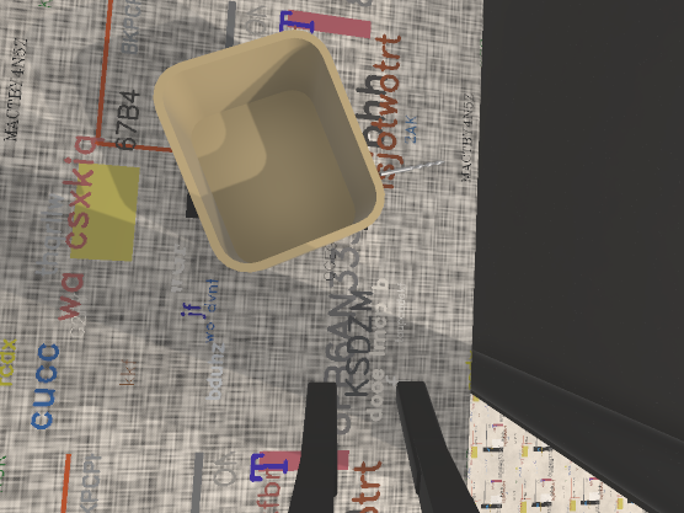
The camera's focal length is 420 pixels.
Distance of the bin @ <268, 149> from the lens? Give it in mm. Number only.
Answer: 291
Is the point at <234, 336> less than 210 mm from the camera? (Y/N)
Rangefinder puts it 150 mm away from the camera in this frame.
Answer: Y
